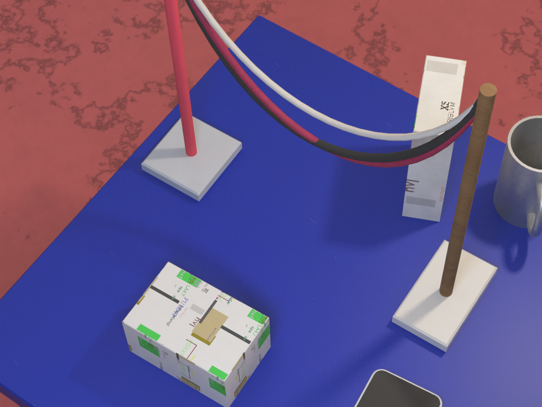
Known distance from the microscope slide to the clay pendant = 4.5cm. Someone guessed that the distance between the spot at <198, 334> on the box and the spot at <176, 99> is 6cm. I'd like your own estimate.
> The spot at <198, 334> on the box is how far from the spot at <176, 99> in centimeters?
Around 103cm, point to point.
